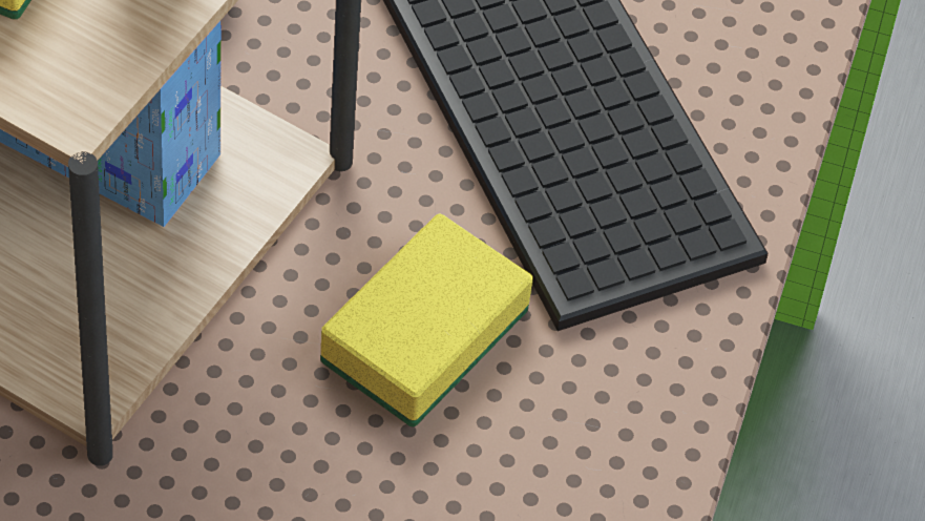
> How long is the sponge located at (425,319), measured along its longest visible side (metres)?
0.11 meters
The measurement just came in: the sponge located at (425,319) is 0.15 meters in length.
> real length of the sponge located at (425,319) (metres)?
0.15 meters
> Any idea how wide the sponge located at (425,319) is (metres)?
0.1 meters
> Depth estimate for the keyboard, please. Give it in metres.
2.58 meters
